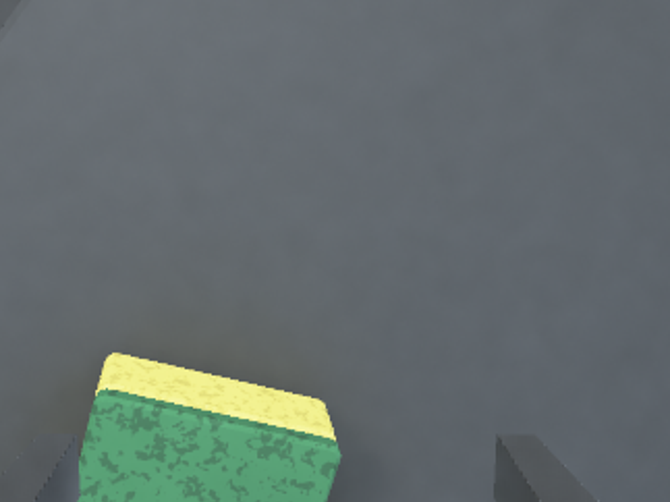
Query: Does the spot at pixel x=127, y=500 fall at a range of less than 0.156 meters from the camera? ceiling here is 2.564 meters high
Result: No
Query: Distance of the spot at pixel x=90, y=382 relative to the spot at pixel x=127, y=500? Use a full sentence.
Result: The segment joining the spot at pixel x=127, y=500 and the spot at pixel x=90, y=382 has a length of 0.036 meters.
